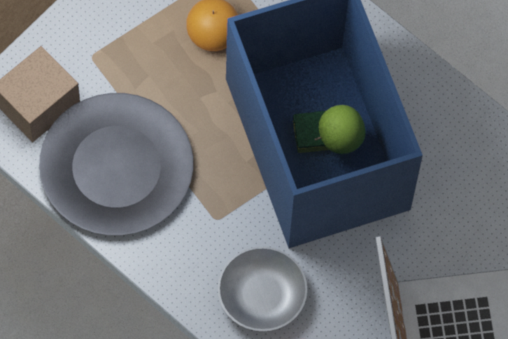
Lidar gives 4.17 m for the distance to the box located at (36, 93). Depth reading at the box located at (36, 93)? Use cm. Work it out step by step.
Depth ≈ 417.0 cm (as stated)
No estimate is needed, so the answer is 417.0 cm.
